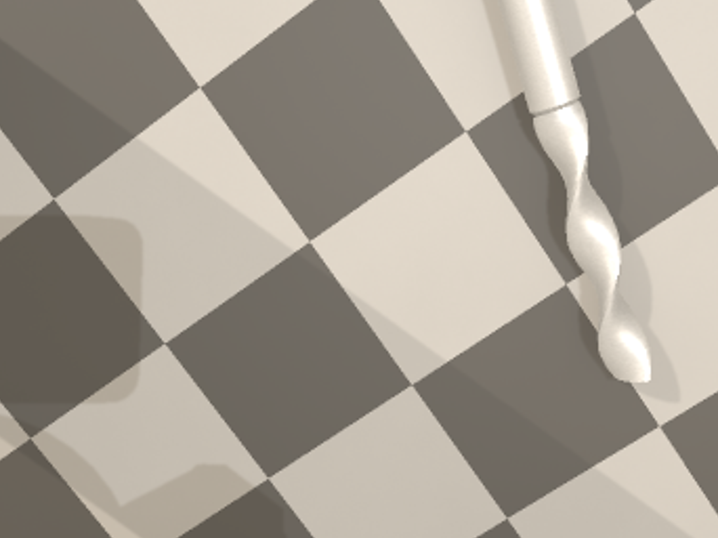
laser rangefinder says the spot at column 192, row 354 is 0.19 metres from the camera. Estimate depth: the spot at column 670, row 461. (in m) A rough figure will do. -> 0.2 metres
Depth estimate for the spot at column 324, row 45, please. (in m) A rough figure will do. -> 0.18 metres
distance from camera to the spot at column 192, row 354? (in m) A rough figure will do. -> 0.19 metres
